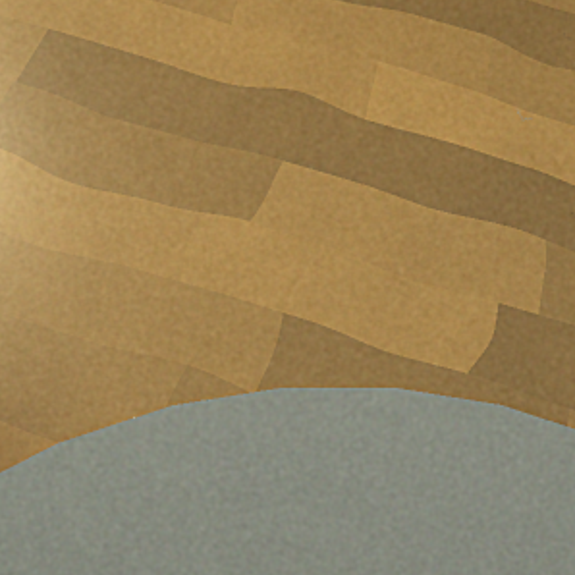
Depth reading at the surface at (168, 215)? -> 20.4 centimetres
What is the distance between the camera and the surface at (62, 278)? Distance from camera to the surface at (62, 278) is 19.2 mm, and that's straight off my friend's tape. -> About 19.2 centimetres, going by the photo. Is 19.2 mm a typo?
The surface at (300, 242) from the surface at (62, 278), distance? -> 5.9 centimetres
